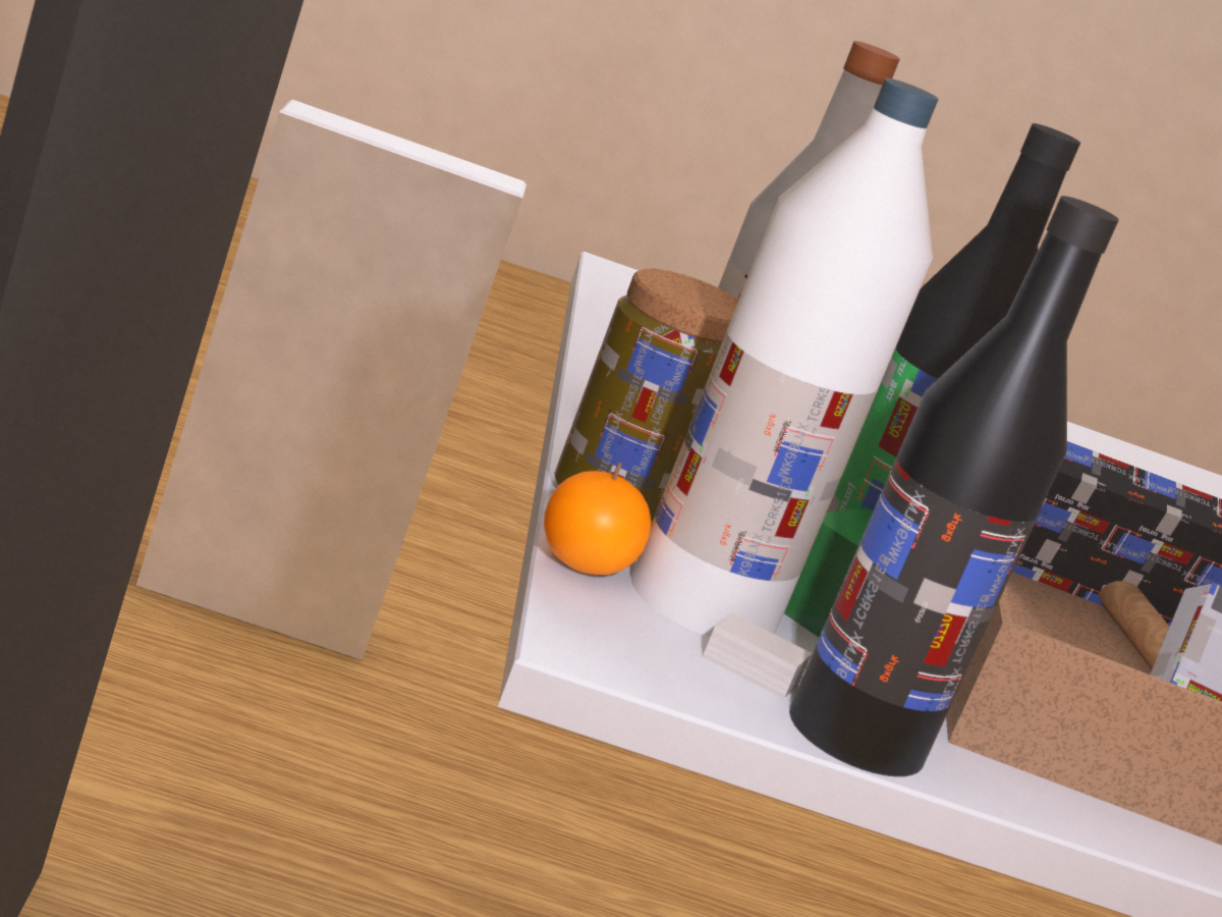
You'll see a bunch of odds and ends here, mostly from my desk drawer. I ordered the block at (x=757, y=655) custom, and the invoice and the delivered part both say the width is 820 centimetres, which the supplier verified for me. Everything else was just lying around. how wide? That 820 centimetres doesn't fit this picture. I'd estimate 2.9 centimetres.
